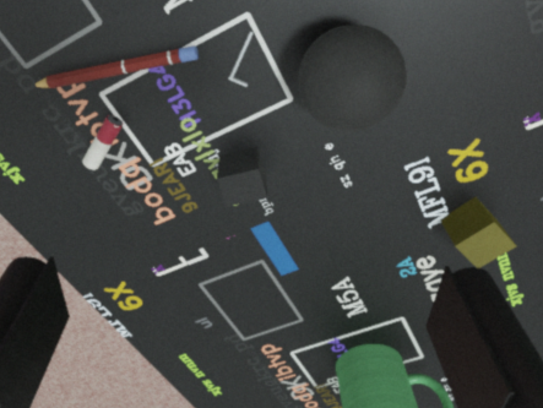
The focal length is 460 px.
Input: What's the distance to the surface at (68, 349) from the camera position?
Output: 167 centimeters
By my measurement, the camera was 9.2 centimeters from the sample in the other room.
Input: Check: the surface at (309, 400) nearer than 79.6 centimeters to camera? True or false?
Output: true
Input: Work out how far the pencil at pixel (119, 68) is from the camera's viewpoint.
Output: 33.2 centimeters
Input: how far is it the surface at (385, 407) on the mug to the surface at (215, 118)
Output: 33.8 centimeters
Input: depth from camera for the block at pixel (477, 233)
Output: 40.3 centimeters
